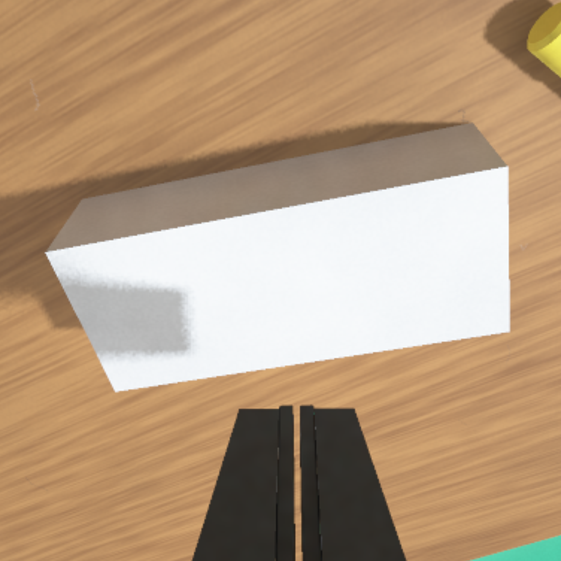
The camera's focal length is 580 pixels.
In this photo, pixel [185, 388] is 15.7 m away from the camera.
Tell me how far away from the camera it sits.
I think there's been a mix-up: it looks like 15.7 cm, not 15.7 m.
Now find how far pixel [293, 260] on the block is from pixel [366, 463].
about 4.3 cm
